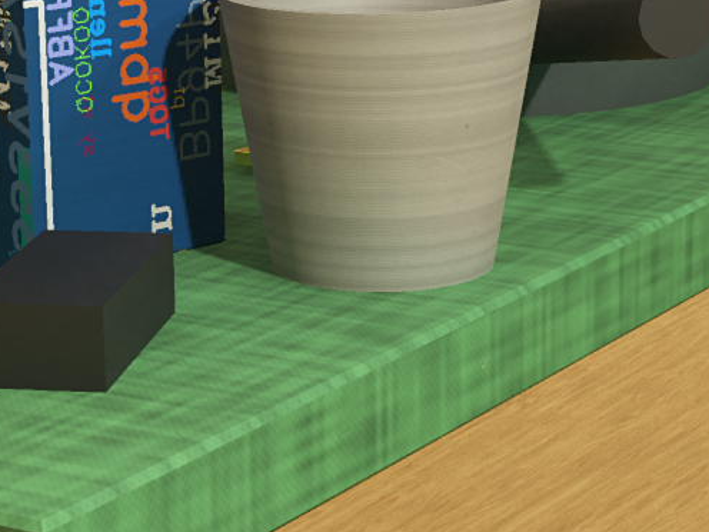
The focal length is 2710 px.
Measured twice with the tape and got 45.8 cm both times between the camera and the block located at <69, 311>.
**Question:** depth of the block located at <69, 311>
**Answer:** 45.8 cm

